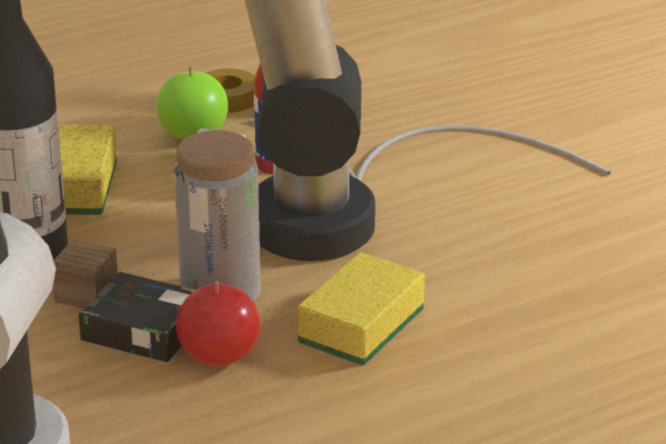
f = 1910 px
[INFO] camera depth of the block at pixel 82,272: 1.65 metres
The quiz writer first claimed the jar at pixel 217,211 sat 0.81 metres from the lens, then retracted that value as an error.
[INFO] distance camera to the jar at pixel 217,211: 1.6 metres
